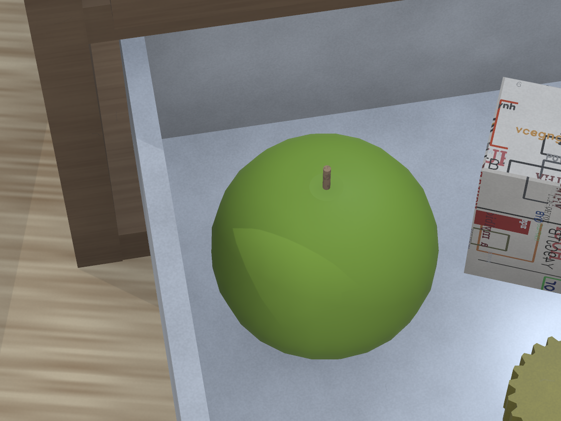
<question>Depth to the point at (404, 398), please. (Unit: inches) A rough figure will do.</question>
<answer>22 in</answer>
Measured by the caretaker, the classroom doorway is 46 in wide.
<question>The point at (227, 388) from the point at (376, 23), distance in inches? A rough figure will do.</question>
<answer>6 in</answer>
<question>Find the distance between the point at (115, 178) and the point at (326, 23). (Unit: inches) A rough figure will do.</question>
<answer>4 in</answer>
